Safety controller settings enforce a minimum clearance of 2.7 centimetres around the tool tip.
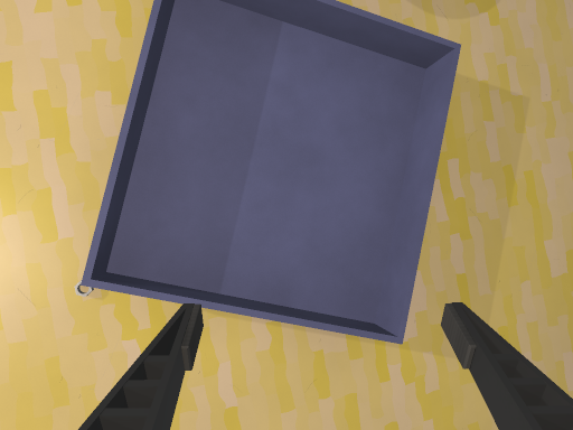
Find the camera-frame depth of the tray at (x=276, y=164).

roughly 28.9 centimetres

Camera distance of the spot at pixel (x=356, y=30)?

roughly 28.4 centimetres

